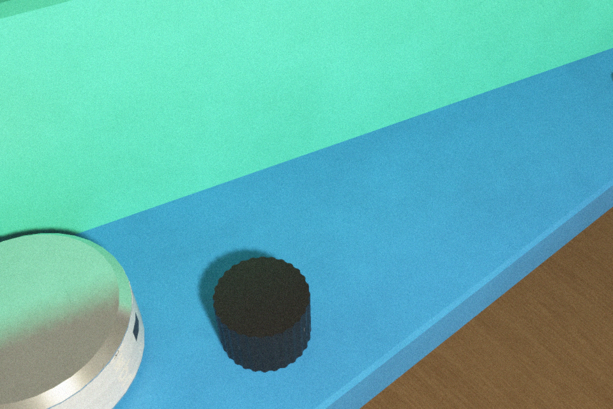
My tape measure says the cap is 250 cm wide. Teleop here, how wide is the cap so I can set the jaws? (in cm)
It looks closer to 3.7 cm, so I'd double-check that 250 cm.

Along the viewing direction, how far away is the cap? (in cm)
27.9 cm.

